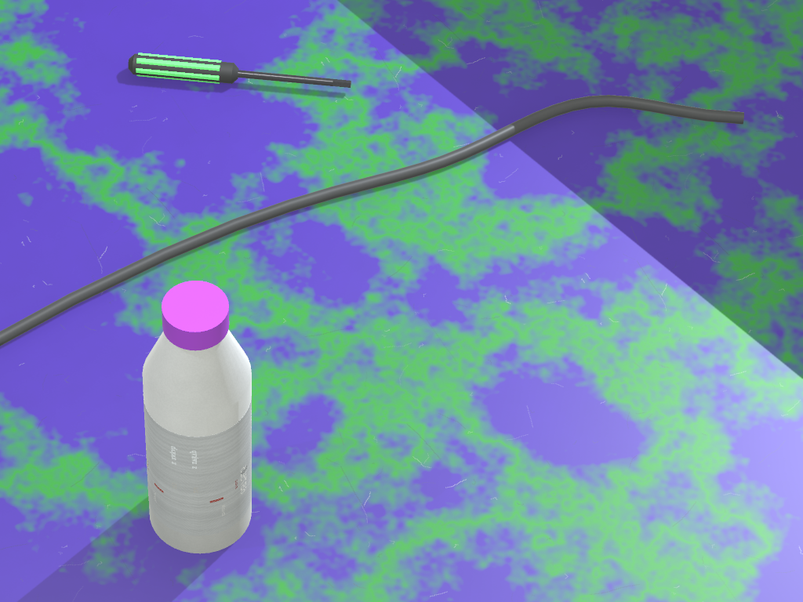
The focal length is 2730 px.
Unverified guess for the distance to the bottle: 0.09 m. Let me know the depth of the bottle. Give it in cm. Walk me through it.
True span ≈ 4.9 cm
Edges: (144, 417), (251, 417)
Span in the image = 251 - 144 = 107 px
Distance from the camera = focal length × true span / span in the image = 2730 × 4.9 / 107 = 125.0 cm
